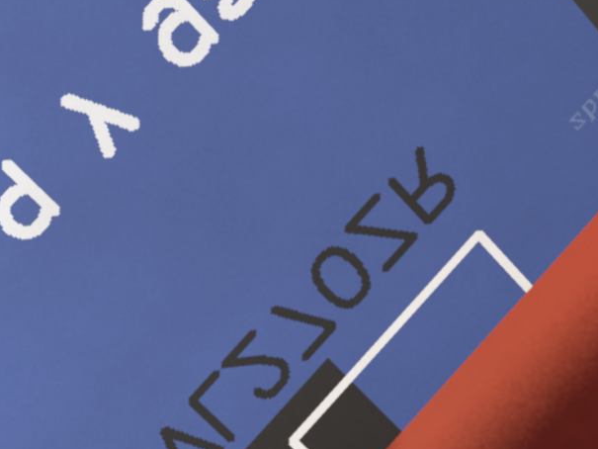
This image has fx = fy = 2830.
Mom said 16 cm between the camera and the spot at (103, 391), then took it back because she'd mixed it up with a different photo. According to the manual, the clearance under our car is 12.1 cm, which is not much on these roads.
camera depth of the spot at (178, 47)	52.3 cm
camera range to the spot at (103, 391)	53.5 cm
